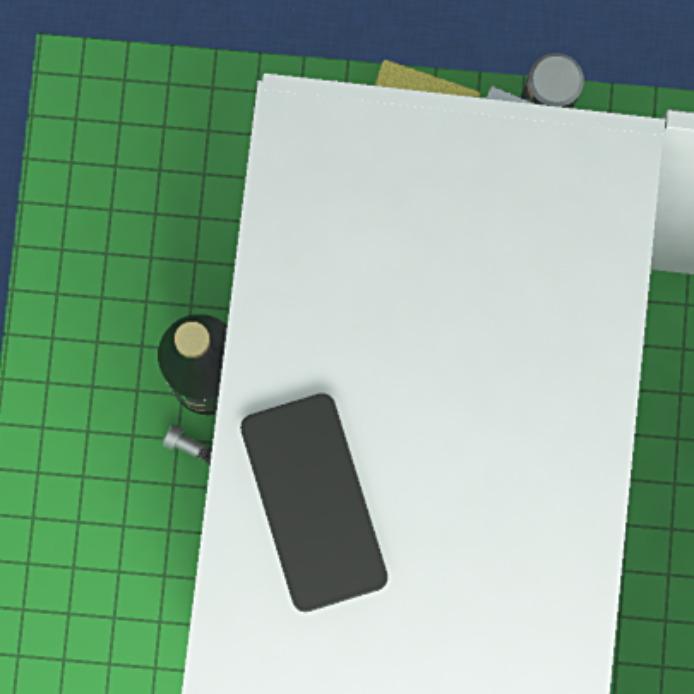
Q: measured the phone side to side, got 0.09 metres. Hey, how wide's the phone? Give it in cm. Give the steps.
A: Real span = 9.0 cm (your figure)
No estimate is needed, so the answer is 9.0 cm.
